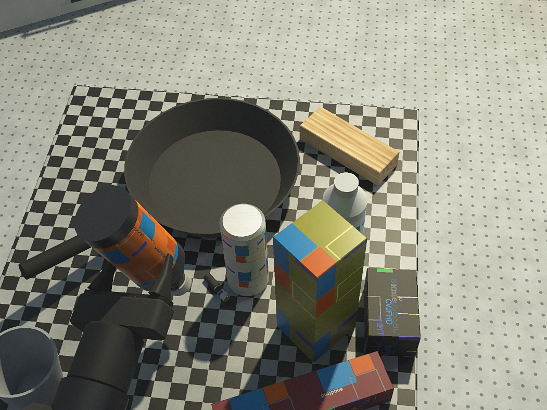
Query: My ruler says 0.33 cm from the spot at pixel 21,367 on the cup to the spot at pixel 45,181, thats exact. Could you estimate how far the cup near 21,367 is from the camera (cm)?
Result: 88.4 cm
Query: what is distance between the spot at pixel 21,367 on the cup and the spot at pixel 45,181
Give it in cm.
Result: 0.33 cm can't be right. It looks like about 29.5 cm.
